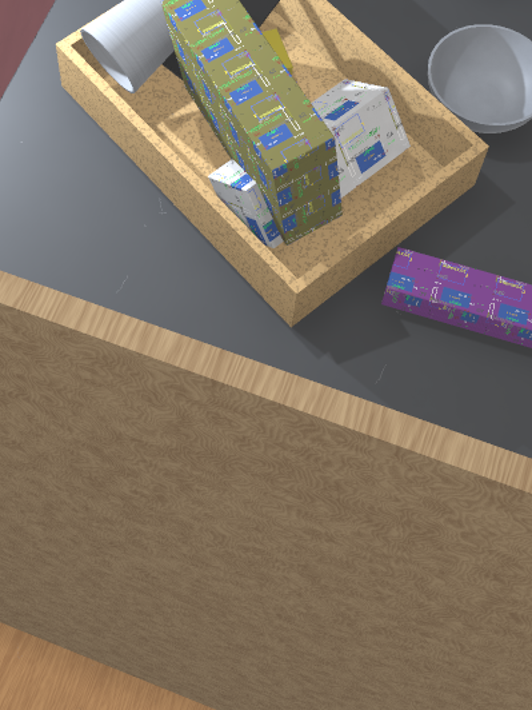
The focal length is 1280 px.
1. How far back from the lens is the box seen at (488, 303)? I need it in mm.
Around 1262 millimeters.
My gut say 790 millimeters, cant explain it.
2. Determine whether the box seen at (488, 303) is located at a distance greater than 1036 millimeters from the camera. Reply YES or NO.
YES.
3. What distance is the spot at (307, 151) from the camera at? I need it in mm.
Around 1119 millimeters.
